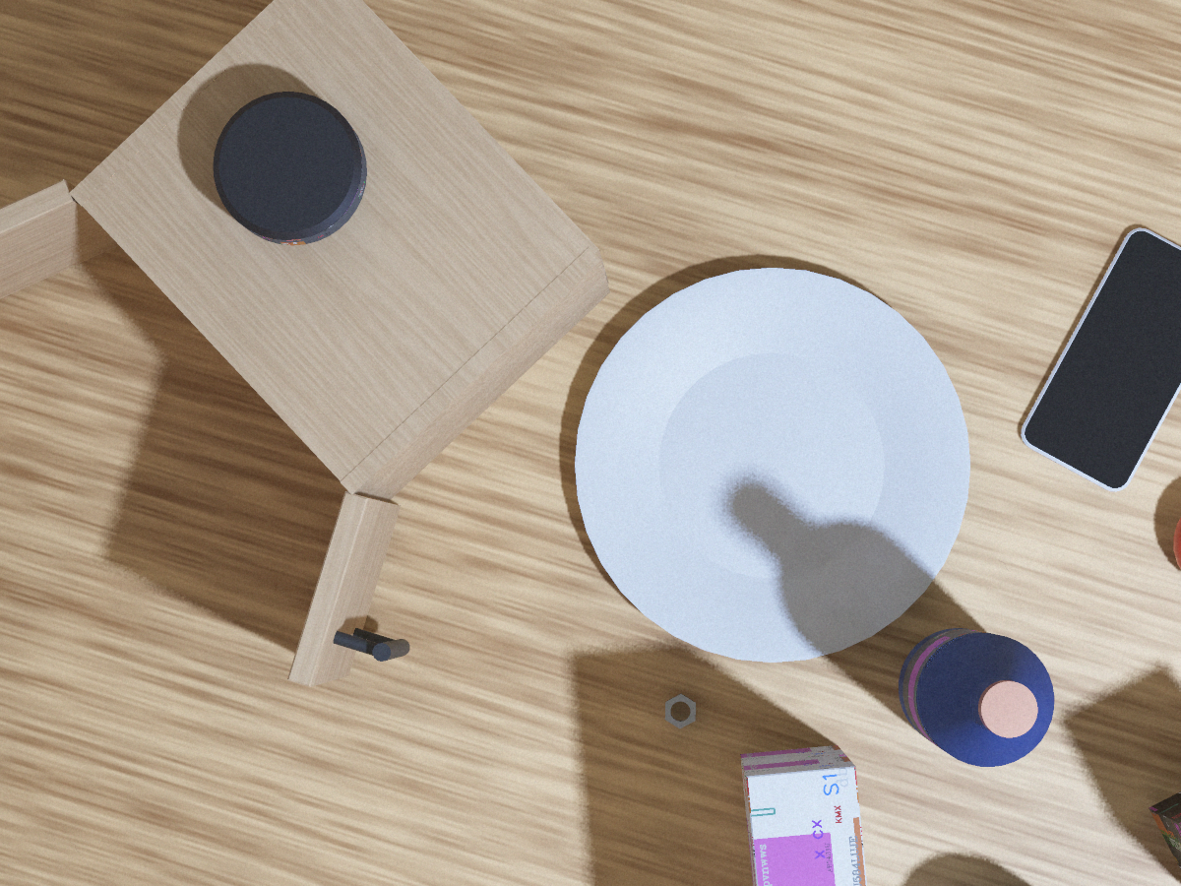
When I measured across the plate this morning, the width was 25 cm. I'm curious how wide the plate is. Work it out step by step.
True size = 25.0 cm (given)
No estimate is needed, so the answer is 25.0 cm.
